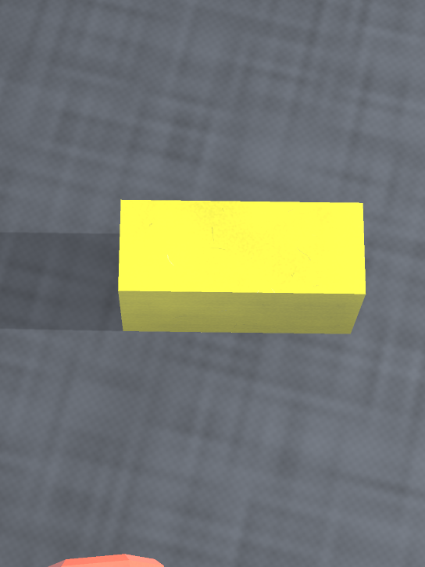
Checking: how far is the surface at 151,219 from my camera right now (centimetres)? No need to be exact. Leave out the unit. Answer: 39
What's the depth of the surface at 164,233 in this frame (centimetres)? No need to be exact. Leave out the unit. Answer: 39
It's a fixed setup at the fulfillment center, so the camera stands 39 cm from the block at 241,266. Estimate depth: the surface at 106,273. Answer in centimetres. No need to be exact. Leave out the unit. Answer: 43
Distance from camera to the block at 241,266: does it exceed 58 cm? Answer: No.
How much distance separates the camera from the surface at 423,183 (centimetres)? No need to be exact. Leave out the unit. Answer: 44
